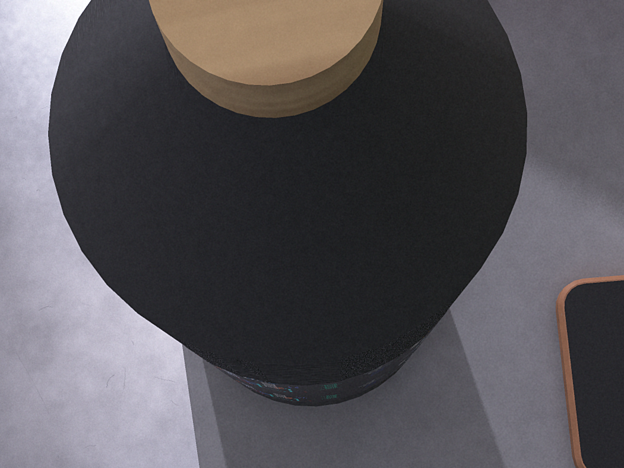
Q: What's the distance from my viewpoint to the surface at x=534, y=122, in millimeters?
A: 478 millimeters
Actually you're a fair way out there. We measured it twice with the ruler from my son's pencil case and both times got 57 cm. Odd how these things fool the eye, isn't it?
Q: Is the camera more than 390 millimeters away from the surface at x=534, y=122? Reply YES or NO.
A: YES
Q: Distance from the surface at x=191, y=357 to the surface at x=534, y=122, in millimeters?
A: 180 millimeters
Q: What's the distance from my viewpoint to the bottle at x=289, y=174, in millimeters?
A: 229 millimeters
